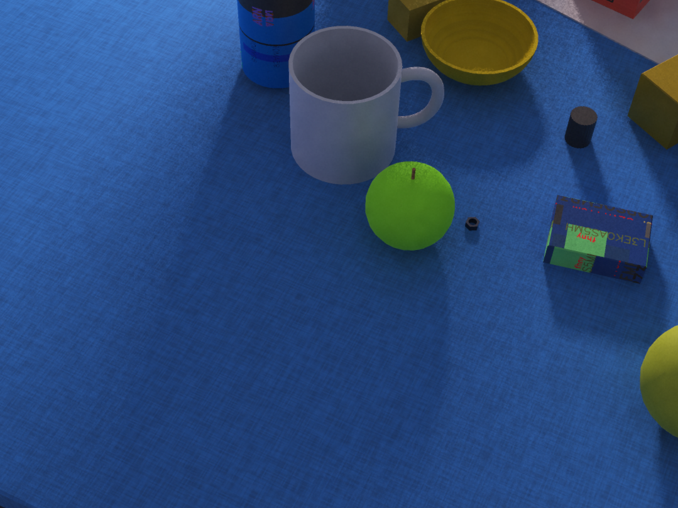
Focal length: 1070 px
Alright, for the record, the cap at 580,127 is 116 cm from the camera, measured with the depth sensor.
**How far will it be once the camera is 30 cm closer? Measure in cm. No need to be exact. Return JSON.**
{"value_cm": 86}

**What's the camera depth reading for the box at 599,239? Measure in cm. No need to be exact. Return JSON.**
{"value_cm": 107}

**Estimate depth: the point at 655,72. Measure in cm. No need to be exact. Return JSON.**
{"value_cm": 116}

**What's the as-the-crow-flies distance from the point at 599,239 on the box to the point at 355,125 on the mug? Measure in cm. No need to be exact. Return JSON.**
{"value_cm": 27}

